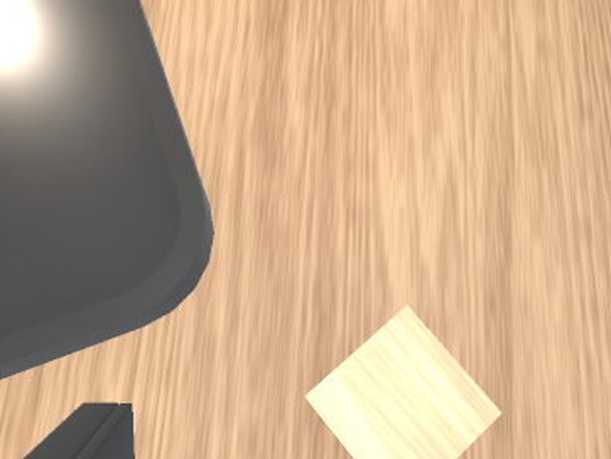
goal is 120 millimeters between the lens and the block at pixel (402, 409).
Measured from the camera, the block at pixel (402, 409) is 147 millimeters away.
